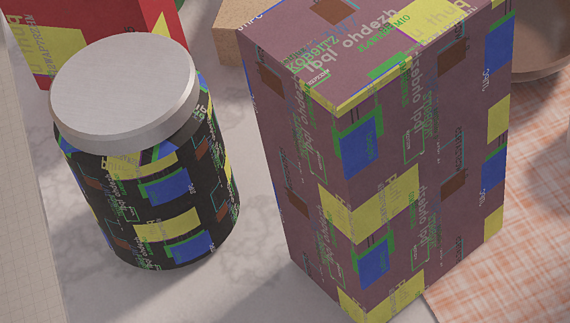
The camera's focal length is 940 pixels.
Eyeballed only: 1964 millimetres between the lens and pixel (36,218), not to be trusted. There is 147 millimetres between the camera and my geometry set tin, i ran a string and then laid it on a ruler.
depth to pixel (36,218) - 1767 millimetres
